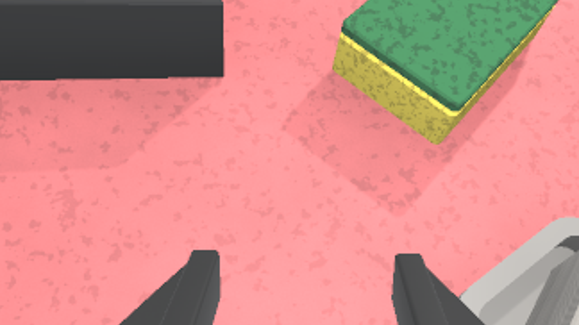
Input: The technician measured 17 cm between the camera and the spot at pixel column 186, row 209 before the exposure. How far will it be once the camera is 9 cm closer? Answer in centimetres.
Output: That would be 8 cm.
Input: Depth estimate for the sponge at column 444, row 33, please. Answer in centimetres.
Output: Depth: 18.4 cm.
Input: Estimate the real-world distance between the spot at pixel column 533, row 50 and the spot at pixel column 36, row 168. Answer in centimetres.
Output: 17.7 cm
